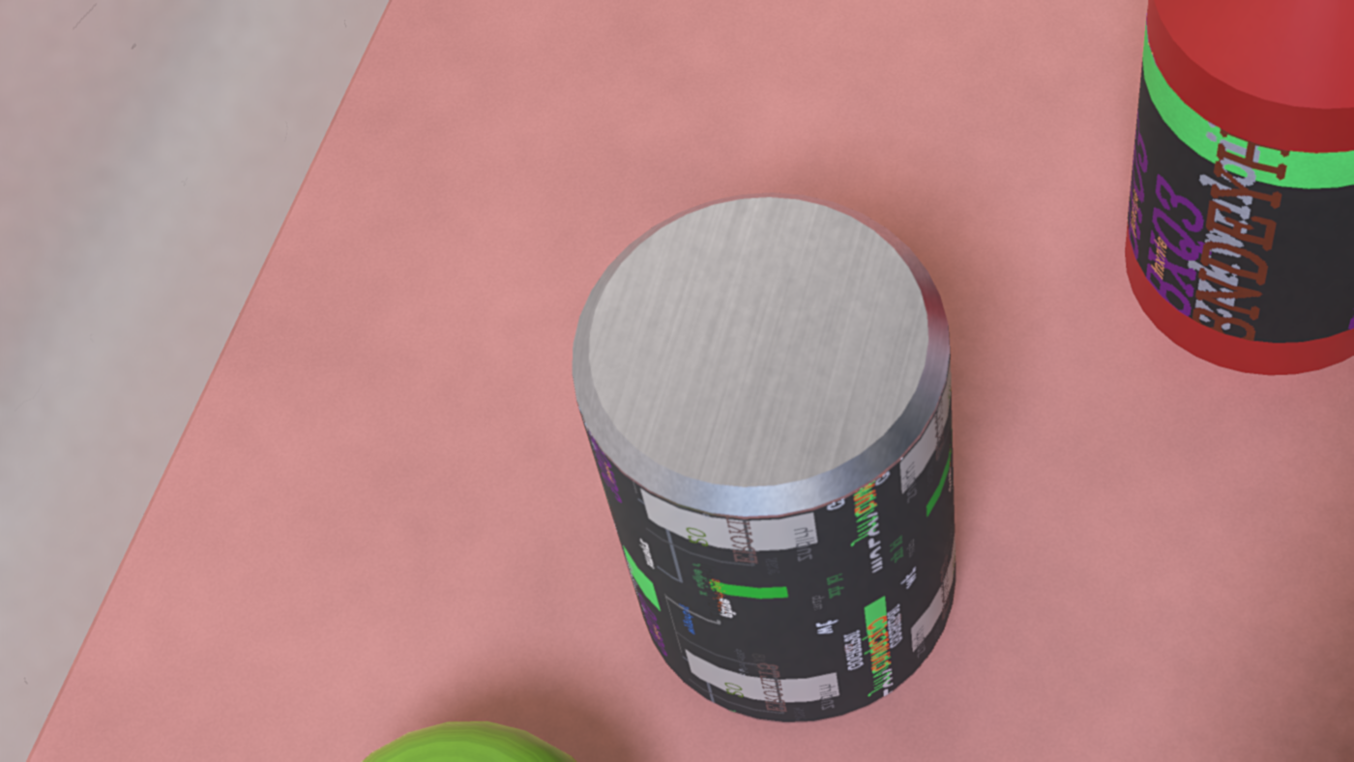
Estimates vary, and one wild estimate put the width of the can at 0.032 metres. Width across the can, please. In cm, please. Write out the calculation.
Distance from the camera: about 44.4 cm
Opposite edges: (596, 463), (951, 452)
Size in the image = sqrt((951 - 596)^2 + (463 - 452)^2) = 355 px
Focal length: about 2250 px
True size = distance from the camera * size in the image / focal length = 44.4 * 355 / 2250 = 7.0 cm
